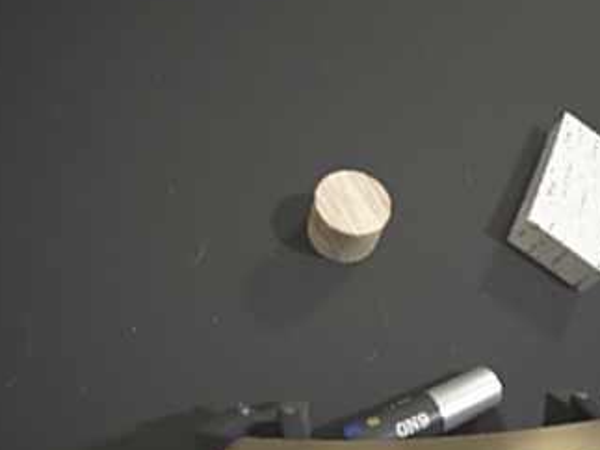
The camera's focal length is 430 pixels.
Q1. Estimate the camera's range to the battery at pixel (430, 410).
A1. The battery at pixel (430, 410) is at a depth of 0.14 metres.

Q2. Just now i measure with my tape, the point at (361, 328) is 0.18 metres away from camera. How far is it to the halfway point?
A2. That comes to 0.09 metres.

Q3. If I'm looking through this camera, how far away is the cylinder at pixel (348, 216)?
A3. The camera is separated from the cylinder at pixel (348, 216) by 0.18 metres.

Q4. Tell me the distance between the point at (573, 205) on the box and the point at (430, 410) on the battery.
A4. In the real scene, the point at (573, 205) on the box and the point at (430, 410) on the battery are separated by 0.14 metres, point to point.

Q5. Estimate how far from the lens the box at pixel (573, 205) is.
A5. The range from the camera to the box at pixel (573, 205) is 0.2 metres.

